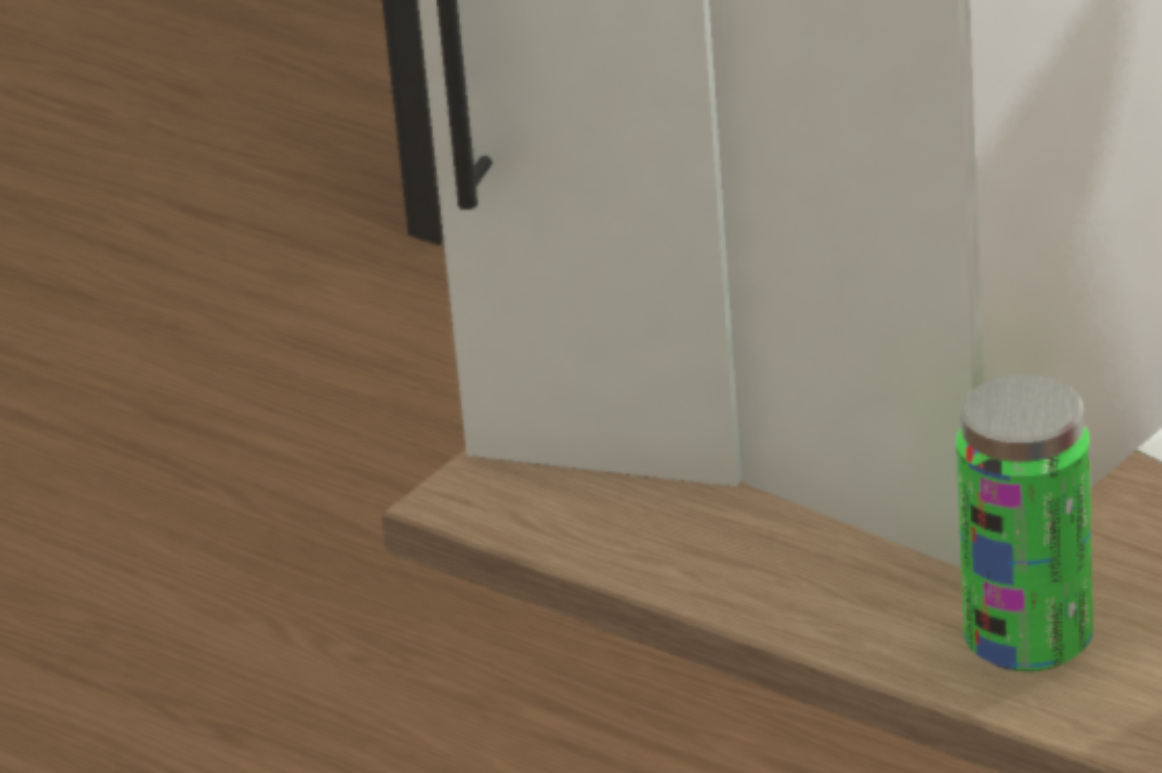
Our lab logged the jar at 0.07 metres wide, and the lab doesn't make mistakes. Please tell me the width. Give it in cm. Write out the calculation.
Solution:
Real size = 7.0 cm (as stated)
So the width is 7.0 cm.
